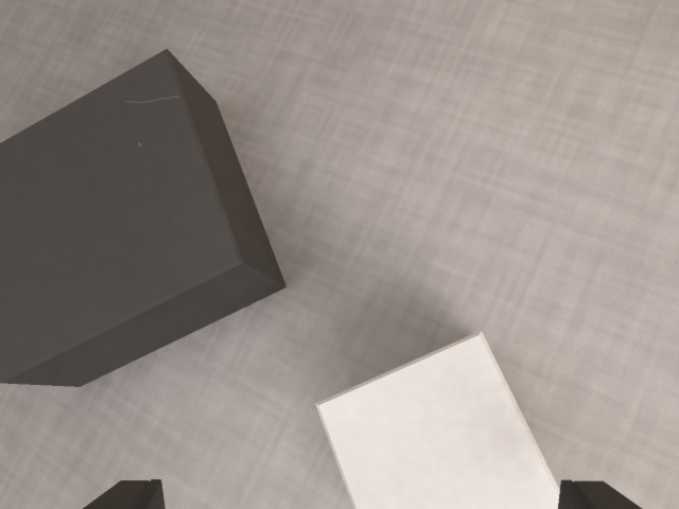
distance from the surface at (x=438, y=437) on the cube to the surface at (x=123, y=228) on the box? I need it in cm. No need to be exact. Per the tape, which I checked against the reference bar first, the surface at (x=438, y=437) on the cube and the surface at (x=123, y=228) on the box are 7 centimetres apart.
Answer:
7 centimetres.
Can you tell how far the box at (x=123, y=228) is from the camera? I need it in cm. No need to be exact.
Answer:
Approx. 11 centimetres.
